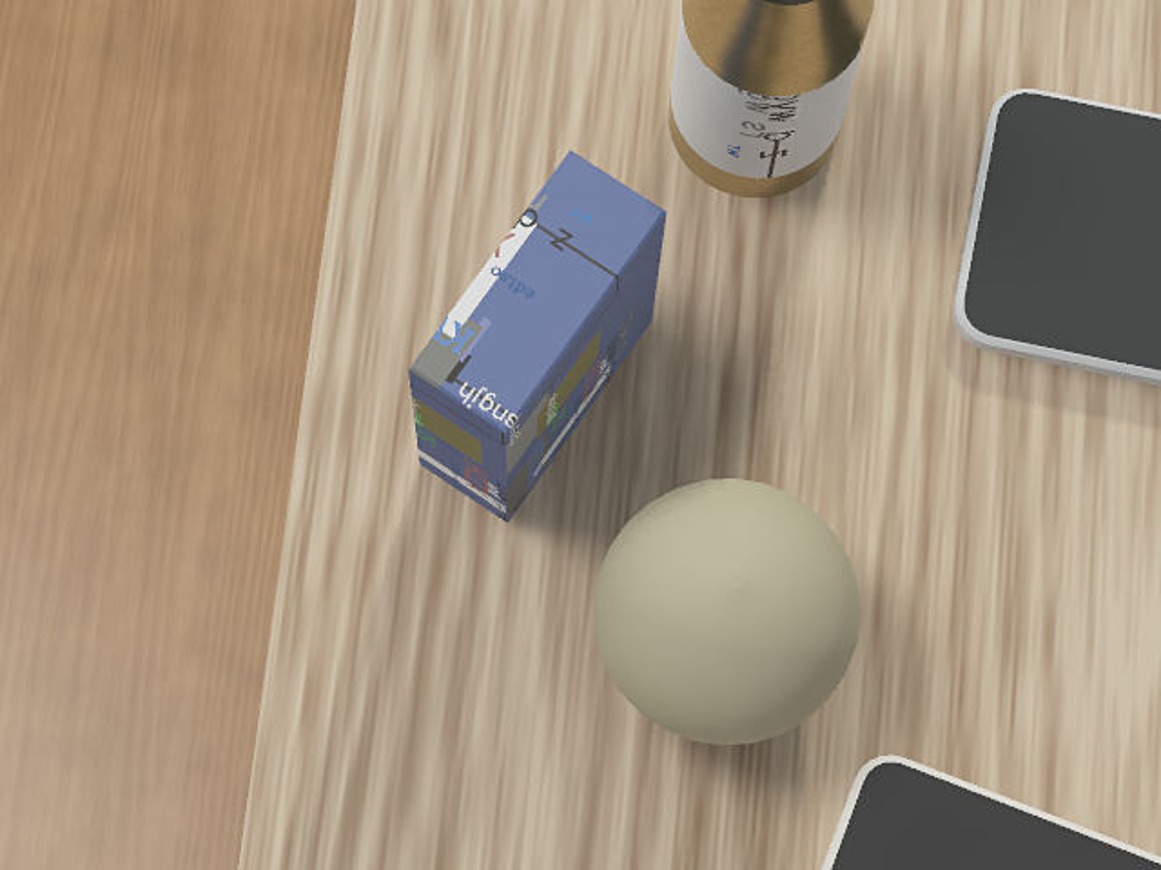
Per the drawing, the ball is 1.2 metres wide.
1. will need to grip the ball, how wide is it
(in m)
It looks closer to 0.066 metres, so I'd double-check that 1.2 metres.
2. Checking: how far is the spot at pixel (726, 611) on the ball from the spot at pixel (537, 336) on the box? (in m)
About 0.08 metres.
